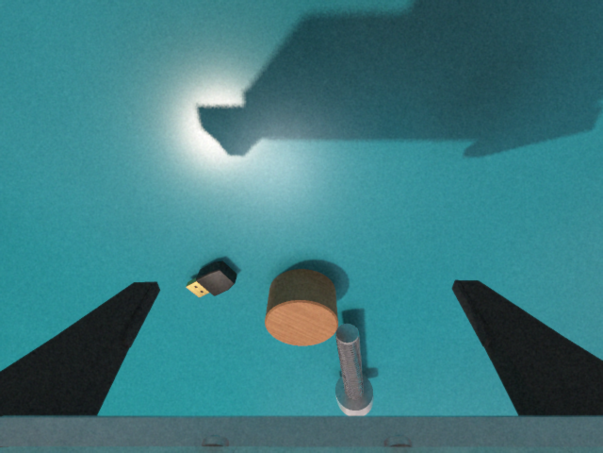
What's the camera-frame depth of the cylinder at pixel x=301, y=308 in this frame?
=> 0.169 m.
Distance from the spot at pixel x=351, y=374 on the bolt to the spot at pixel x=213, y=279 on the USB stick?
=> 0.121 m.
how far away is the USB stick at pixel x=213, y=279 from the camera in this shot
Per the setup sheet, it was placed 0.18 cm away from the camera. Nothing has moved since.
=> Roughly 0.18 m. The 0.18 cm figure must have the wrong number or unit.
